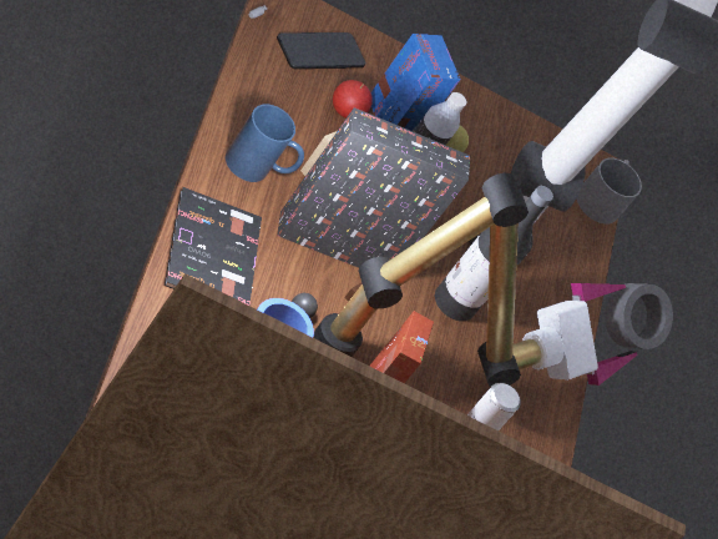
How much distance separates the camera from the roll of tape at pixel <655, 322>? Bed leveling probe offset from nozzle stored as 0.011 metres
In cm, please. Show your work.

True size ≈ 11.7 cm
Opposite edges: (605, 316), (672, 316)
Apparent size = 672 - 605 = 67 px
Focal length ≈ 2430 px
Distance from the camera = focal length * true size / apparent size = 2430 * 11.7 / 67 = 424.3 cm
